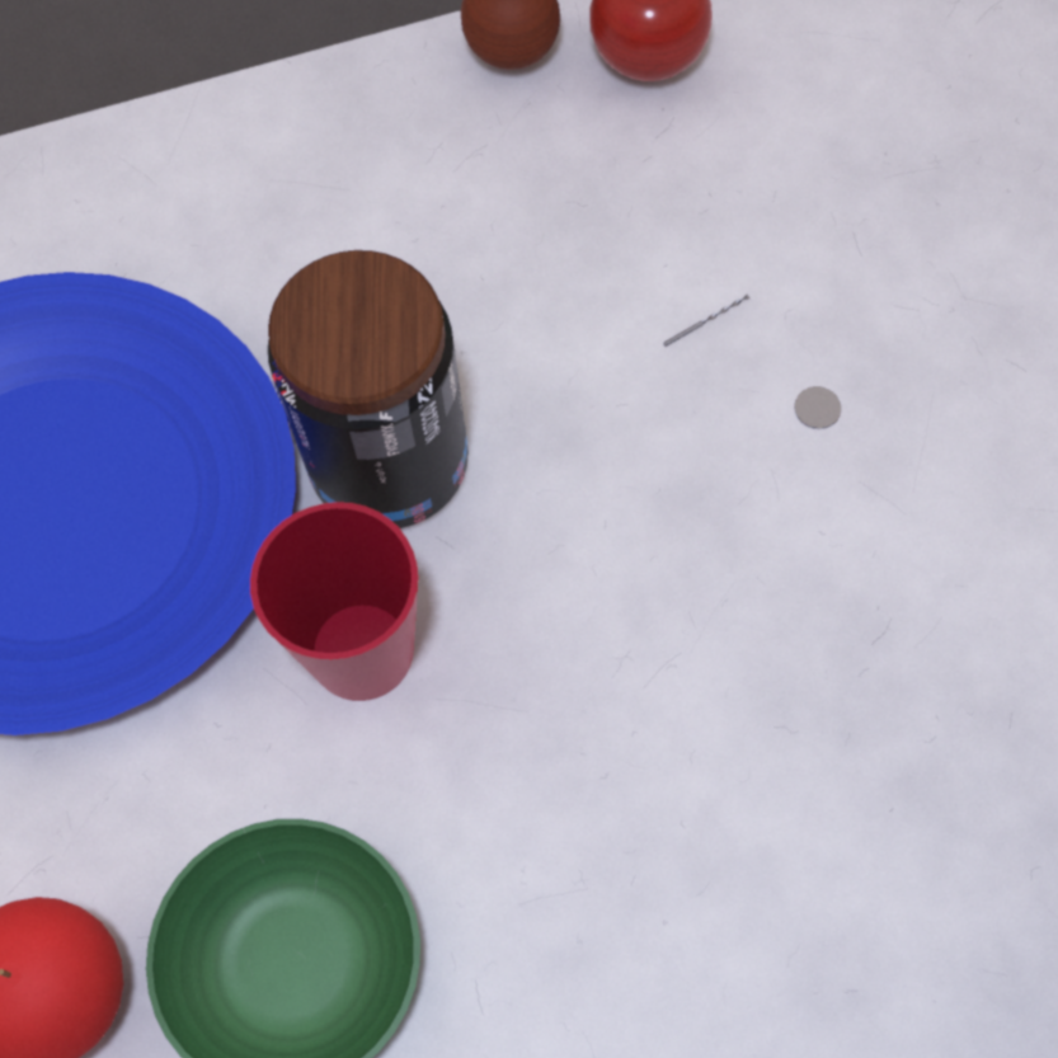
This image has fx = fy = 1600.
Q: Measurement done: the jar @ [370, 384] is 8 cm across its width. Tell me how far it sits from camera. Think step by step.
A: Actual span: about 8.0 cm (as stated)
Edges: (287, 417), (454, 361)
Apparent span = sqrt((454 - 287)^2 + (417 - 361)^2) = 176 px
Distance = focal length * actual span / apparent span = 1600 * 8.0 / 176 = 72.7 cm
